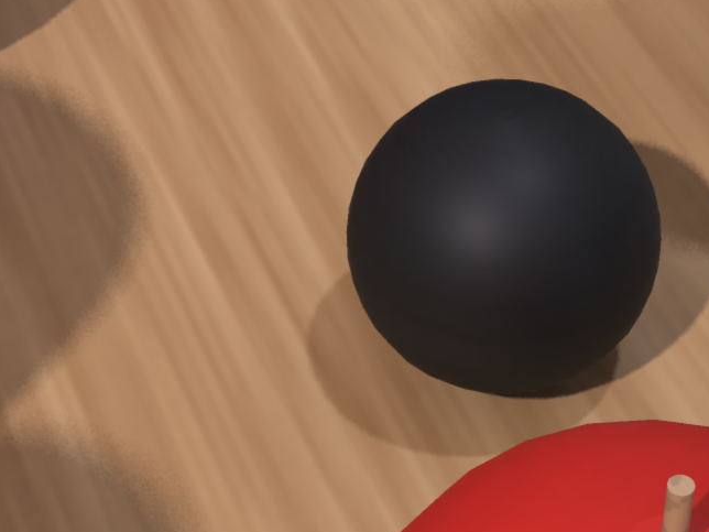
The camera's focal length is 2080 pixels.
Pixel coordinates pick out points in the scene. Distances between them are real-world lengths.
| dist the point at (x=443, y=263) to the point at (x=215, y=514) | 4.7 cm |
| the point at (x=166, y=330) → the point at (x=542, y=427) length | 5.7 cm |
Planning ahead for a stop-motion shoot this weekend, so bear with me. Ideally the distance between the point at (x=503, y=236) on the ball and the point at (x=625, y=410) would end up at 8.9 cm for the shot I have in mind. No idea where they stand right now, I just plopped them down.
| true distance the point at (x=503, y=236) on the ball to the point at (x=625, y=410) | 4.1 cm |
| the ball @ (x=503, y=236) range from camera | 26.2 cm |
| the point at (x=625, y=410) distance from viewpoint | 28.8 cm |
